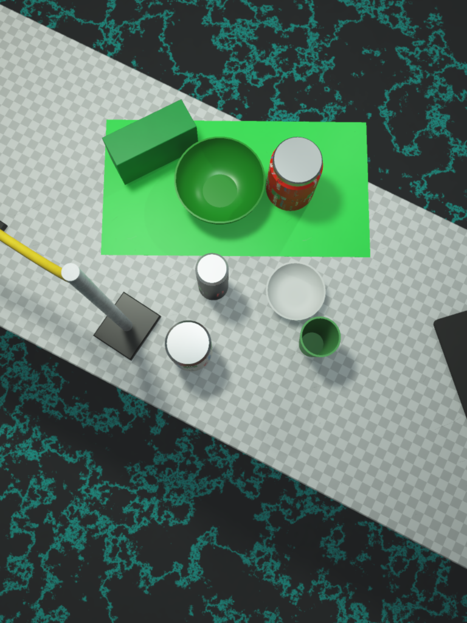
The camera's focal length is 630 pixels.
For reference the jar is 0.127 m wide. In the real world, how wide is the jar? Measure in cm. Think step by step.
Real size ≈ 12.7 cm (your figure)
Answer: 12.7 cm
